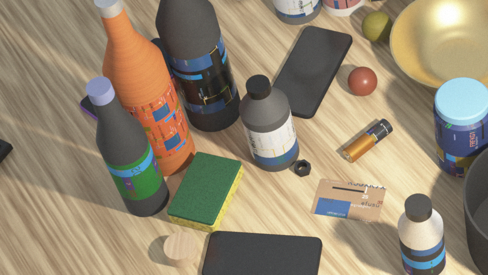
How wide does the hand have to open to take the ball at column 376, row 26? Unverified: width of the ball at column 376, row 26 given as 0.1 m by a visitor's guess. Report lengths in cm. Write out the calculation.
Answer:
Distance from the camera ≈ 156.3 cm
Opposite edges: (361, 26), (392, 26)
Size in pixels = 392 - 361 = 31 px
Focal length ≈ 1150 px
Actual size = distance from the camera × size in pixels / focal length = 156.3 × 31 / 1150 = 4.2 cm
